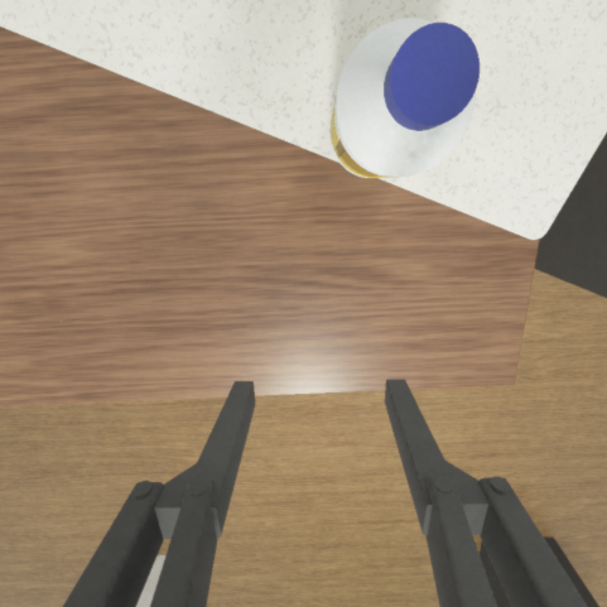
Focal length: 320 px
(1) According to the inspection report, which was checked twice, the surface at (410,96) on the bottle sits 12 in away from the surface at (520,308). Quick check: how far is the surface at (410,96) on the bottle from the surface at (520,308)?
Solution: 12 in
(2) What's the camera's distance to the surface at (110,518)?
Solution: 78.3 in
